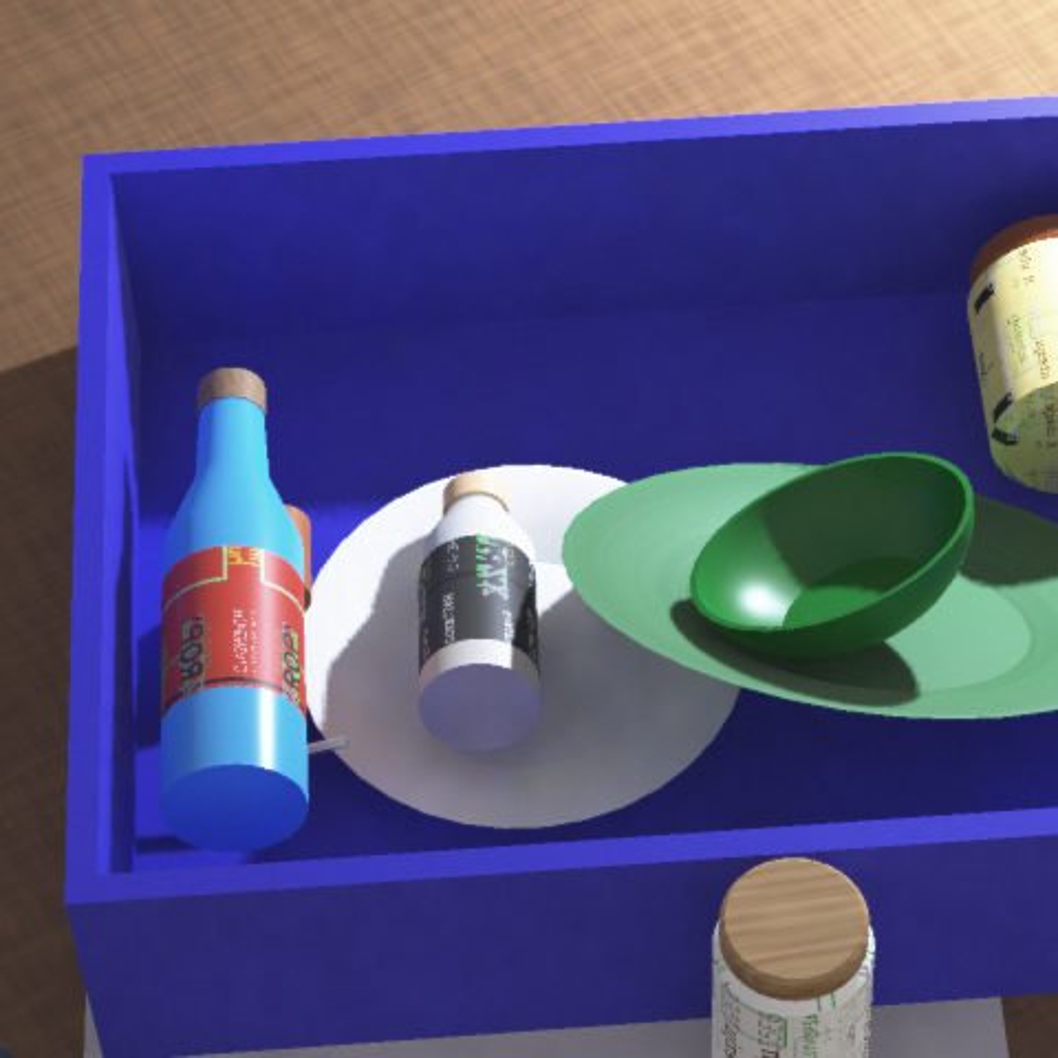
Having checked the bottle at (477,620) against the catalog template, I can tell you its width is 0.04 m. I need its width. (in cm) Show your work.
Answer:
Real size ≈ 4.0 cm (given)
Answer: 4.0 cm
